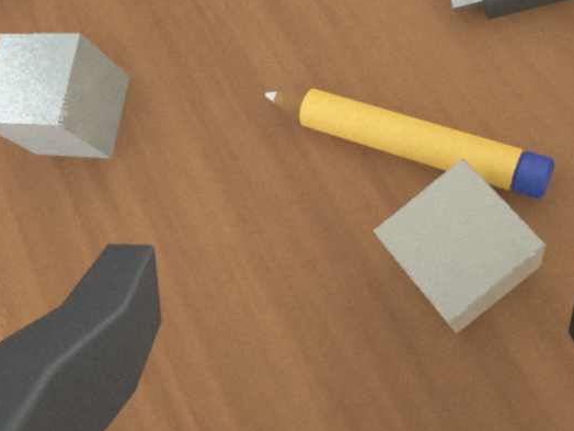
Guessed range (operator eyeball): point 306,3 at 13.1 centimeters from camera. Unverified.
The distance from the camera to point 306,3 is 21.7 centimeters.
